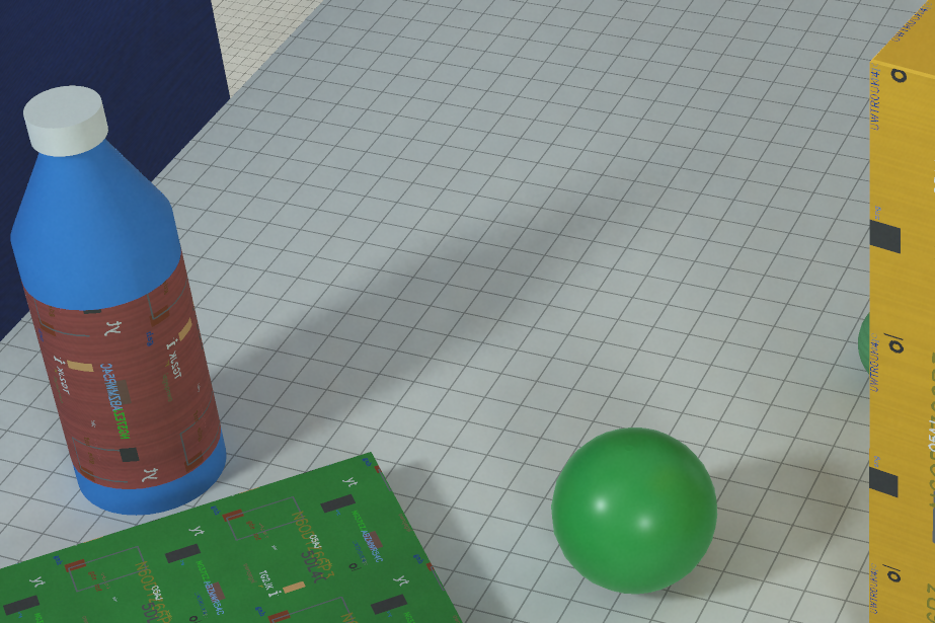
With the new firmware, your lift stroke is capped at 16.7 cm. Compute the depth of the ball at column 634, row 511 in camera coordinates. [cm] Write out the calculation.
True size ≈ 6.5 cm
Opposite edges: (575, 452), (692, 569)
Size in the image = √((692 - 575)² + (569 - 452)²) = 165 px
Focal length ≈ 2450 px
Depth = focal length · true size / size in the image = 2450 · 6.5 / 165 = 96.5 cm
